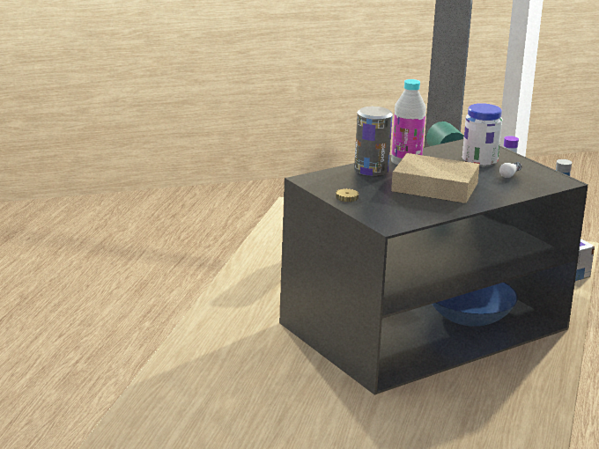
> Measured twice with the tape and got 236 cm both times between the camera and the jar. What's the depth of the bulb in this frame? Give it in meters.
The depth is 2.32 m.
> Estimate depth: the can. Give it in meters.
The depth is 2.3 m.
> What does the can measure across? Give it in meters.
0.06 m wide.
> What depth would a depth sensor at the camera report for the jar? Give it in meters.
From what you told me, 2.36 m.
